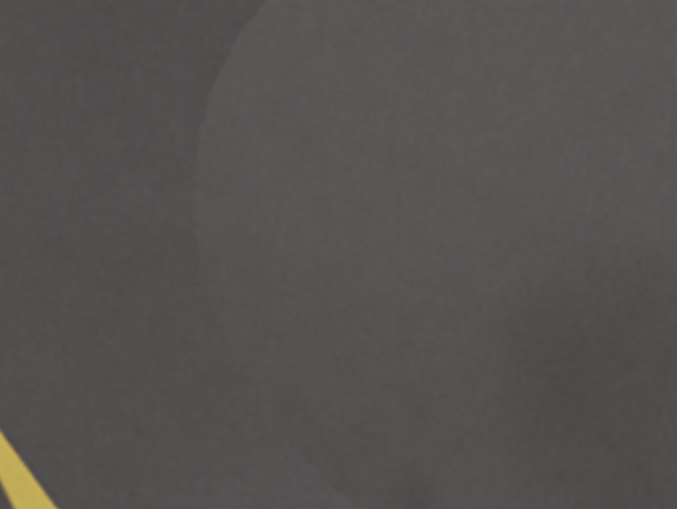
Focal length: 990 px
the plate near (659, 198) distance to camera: 15.9 centimeters.
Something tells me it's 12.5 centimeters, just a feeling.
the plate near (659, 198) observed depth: 15.9 centimeters.
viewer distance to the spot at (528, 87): 16.2 centimeters.
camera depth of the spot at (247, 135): 19.4 centimeters.
